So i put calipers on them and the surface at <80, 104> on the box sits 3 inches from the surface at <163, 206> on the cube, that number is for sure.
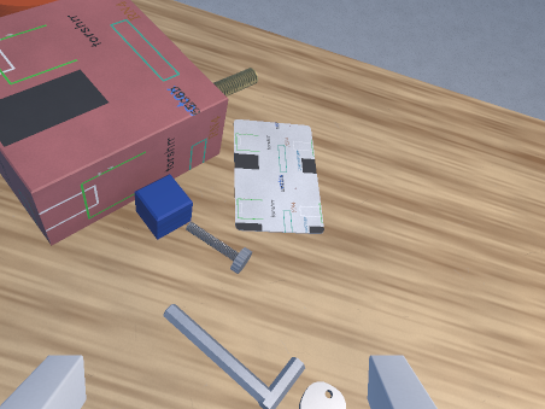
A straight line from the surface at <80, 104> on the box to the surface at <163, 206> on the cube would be 3 inches long.
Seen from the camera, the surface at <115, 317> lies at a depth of 11 inches.
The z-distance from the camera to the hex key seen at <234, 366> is 11 inches.
